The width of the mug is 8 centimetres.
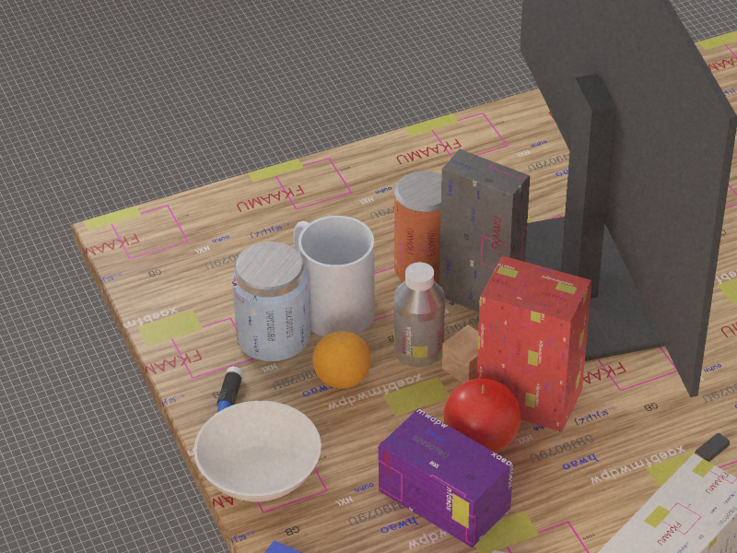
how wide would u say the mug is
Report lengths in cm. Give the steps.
Actual span = 8.0 cm, as given
No estimate is needed, so the answer is 8.0 cm.
